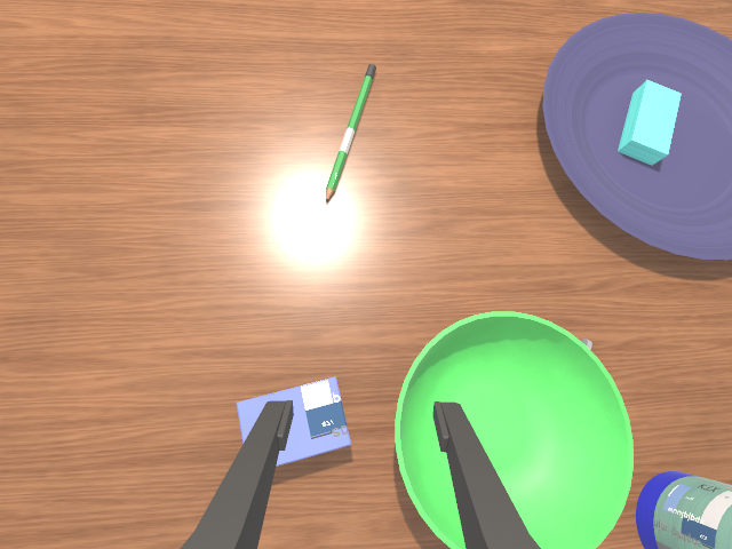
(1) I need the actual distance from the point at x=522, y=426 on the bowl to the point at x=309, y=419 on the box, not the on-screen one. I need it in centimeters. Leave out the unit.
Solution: 14.6
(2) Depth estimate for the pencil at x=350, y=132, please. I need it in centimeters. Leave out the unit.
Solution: 30.9
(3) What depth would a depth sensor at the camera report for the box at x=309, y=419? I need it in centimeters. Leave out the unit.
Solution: 23.3
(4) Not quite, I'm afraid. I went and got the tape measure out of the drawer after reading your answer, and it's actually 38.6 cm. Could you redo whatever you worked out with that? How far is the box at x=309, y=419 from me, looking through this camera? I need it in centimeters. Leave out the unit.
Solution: 38.6
